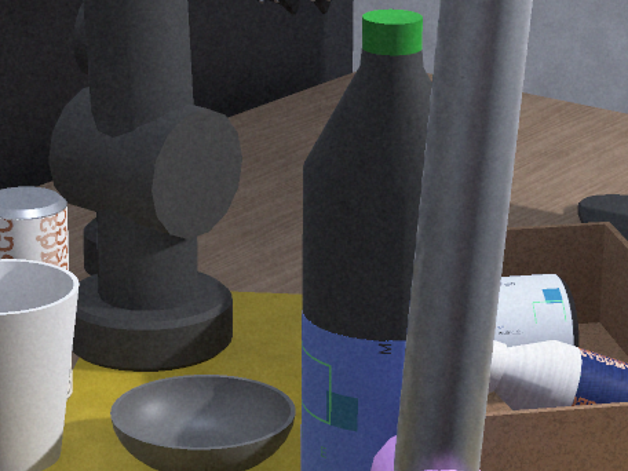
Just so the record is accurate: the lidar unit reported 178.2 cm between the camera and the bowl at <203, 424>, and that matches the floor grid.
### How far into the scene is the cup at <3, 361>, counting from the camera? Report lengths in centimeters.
167 cm.

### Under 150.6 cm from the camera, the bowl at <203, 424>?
No.

